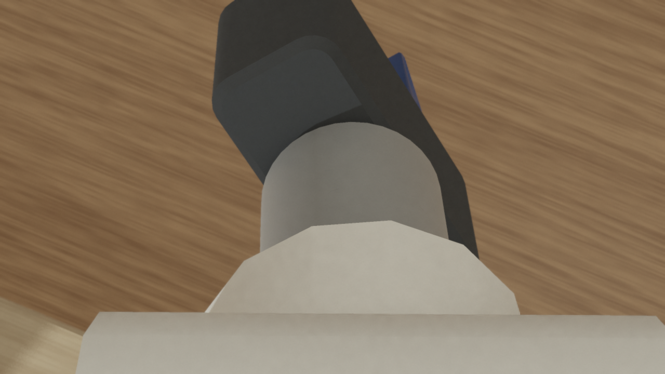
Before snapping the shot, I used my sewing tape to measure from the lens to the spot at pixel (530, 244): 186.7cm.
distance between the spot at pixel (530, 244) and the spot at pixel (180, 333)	149.6cm
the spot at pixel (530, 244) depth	186.7cm
